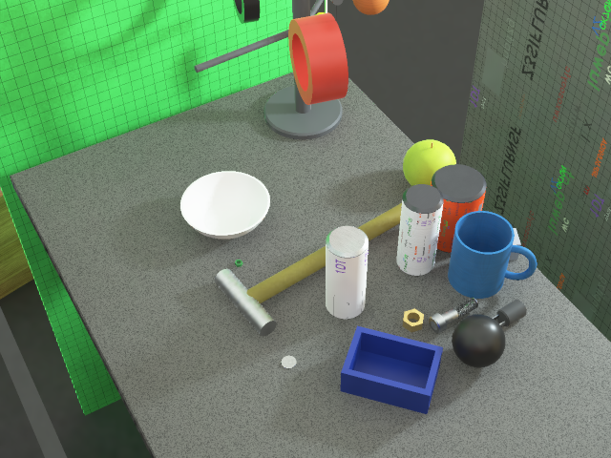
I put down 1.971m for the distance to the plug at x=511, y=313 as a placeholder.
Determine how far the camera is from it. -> about 1.178m
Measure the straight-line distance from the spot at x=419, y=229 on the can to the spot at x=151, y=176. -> about 0.451m
